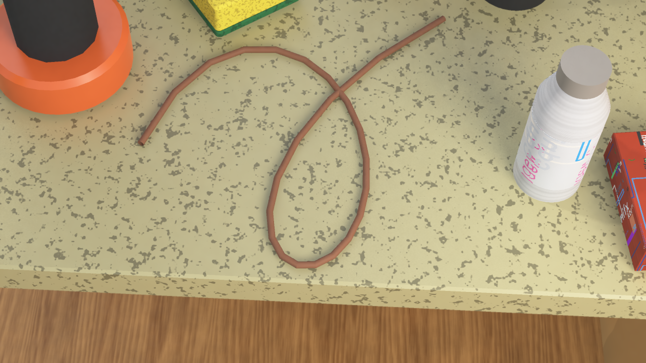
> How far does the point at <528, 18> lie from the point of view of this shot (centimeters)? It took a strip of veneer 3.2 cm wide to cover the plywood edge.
roughly 82.4 centimeters
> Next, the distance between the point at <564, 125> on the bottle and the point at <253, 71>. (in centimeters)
roughly 23 centimeters
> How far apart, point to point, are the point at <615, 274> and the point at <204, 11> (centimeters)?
roughly 33.6 centimeters
